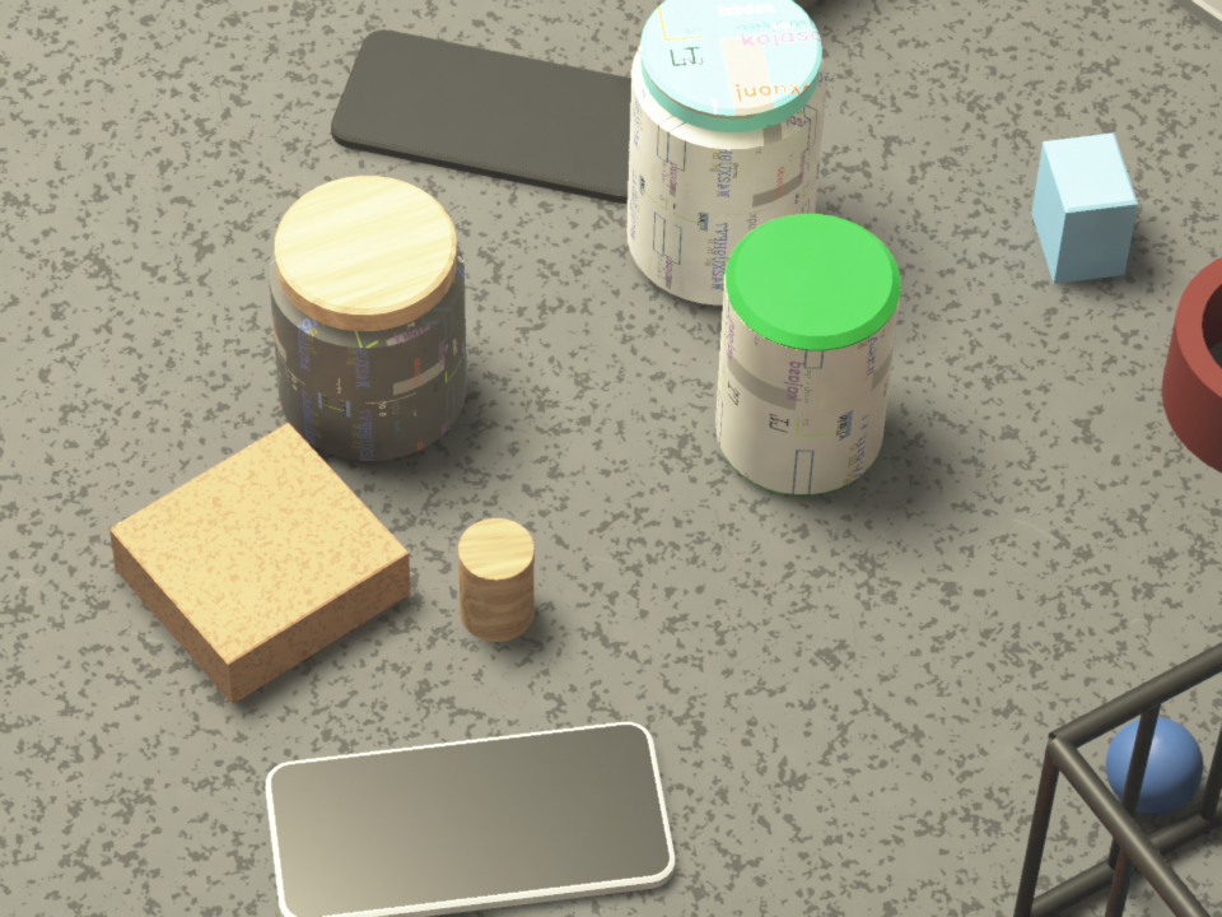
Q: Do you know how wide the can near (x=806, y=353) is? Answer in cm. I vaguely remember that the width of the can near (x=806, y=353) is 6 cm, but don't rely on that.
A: Around 7 cm, I'd say.
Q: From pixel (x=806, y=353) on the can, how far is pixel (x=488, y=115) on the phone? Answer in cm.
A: ~27 cm
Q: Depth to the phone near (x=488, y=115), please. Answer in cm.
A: Roughly 183 cm.
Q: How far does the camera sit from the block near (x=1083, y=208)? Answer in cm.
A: I'd estimate 175 cm.
